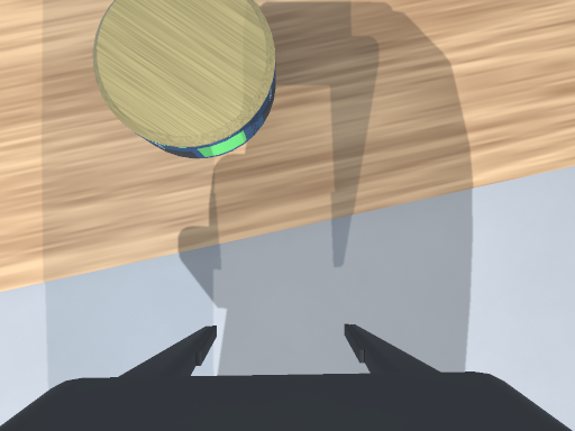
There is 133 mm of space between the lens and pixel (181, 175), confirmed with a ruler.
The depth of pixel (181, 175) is 133 mm.
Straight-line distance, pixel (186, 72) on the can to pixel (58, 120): 65 mm.
